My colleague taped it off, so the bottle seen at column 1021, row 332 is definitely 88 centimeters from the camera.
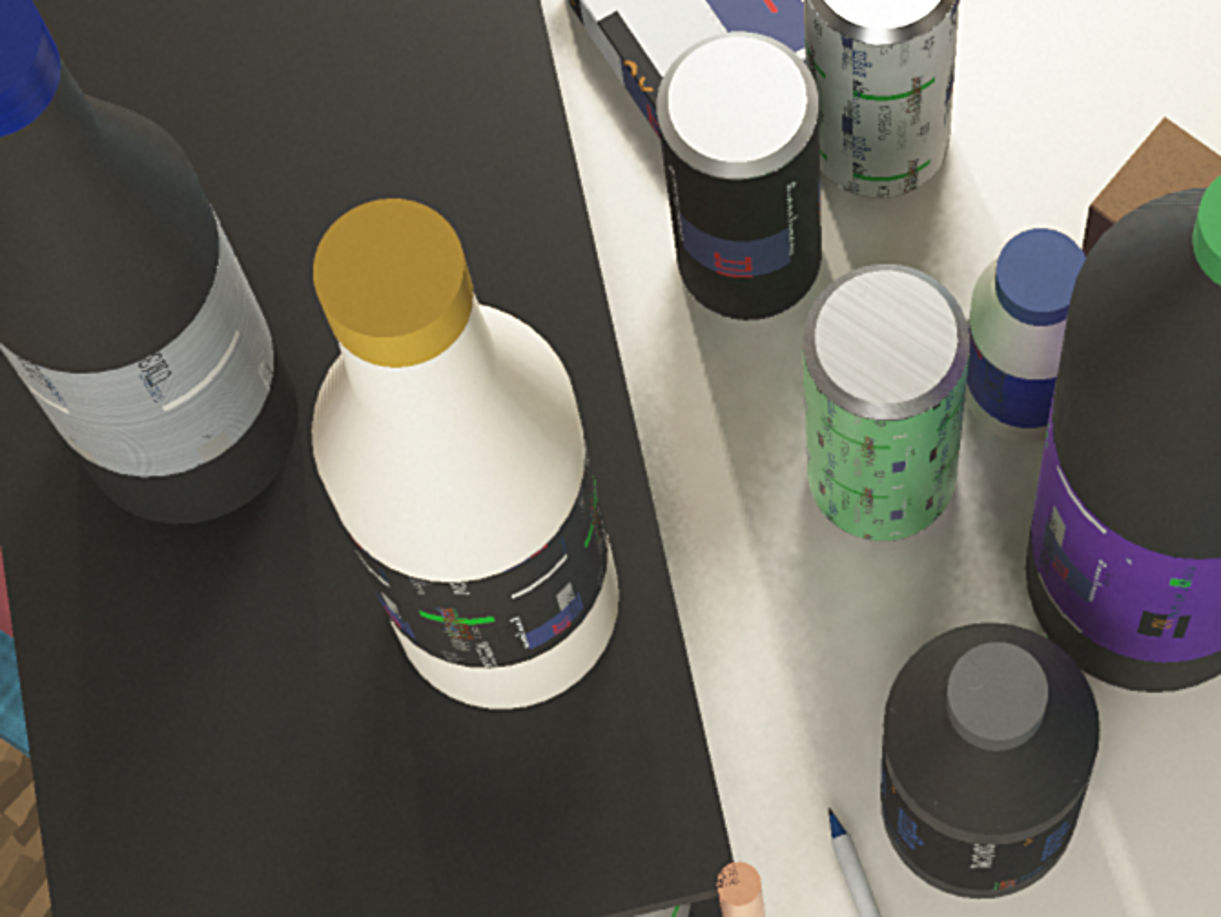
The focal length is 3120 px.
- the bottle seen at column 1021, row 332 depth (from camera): 88 centimeters
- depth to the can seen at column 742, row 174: 85.9 centimeters
